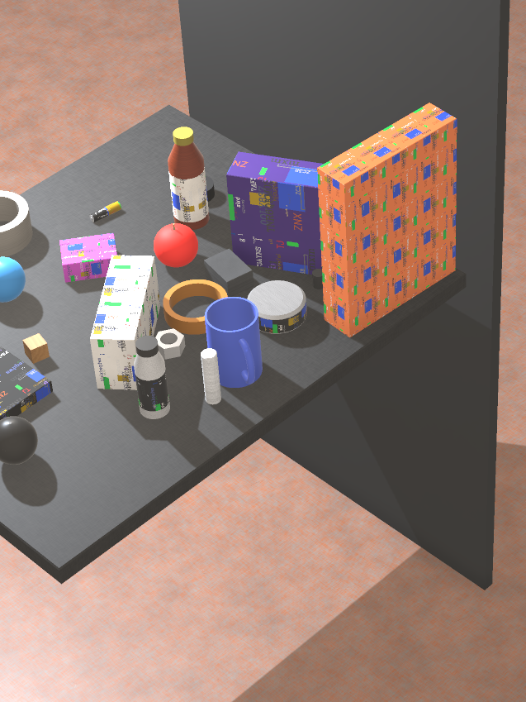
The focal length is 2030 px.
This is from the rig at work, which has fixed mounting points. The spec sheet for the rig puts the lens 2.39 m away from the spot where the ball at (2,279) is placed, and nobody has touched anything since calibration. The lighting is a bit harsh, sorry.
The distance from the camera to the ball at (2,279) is 2.39 m.
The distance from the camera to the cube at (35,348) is 2.33 m.
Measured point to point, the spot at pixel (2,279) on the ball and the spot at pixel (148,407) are 0.27 m apart.
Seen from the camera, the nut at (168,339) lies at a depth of 2.35 m.
